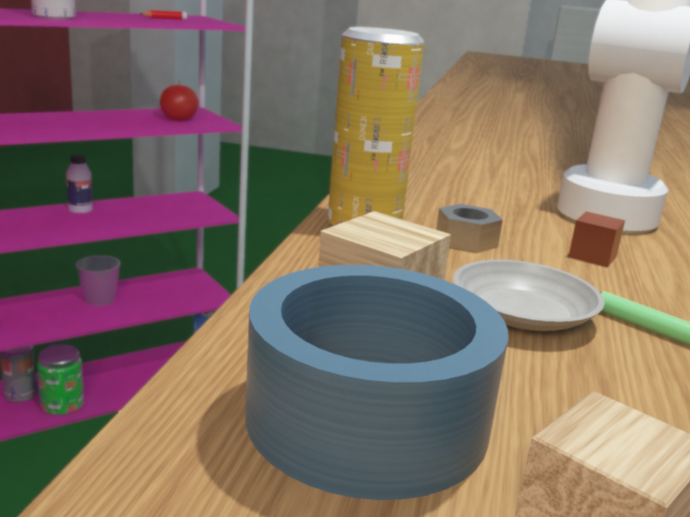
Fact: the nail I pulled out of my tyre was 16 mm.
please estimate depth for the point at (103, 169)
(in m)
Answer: Around 3.304 m.
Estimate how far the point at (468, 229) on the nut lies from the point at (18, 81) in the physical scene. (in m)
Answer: Around 3.562 m.
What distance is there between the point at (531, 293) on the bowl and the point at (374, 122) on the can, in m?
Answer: Around 0.146 m.
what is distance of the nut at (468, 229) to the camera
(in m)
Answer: Around 0.498 m.
